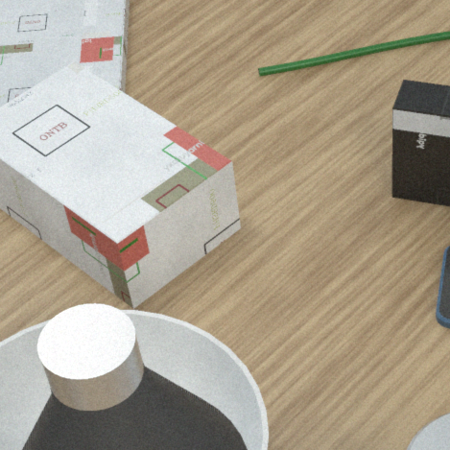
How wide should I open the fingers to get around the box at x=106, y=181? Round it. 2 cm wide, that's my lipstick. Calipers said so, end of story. 11 cm
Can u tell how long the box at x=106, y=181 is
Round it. 18 cm
